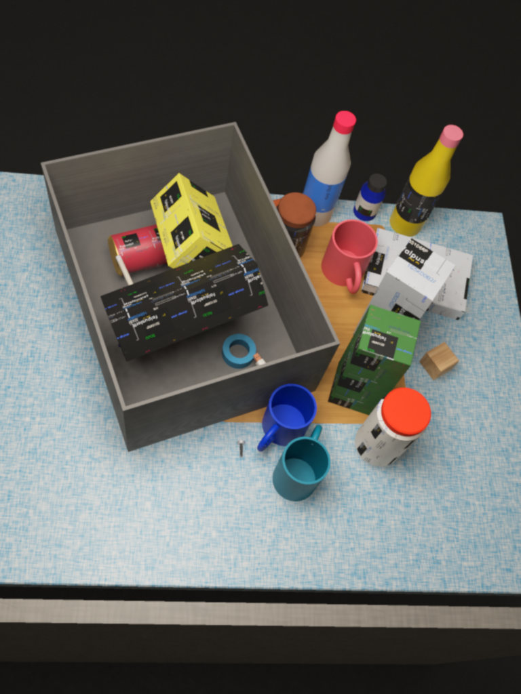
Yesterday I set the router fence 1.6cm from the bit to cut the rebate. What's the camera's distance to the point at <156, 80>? 219.7cm.
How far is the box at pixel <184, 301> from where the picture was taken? 94.4cm.
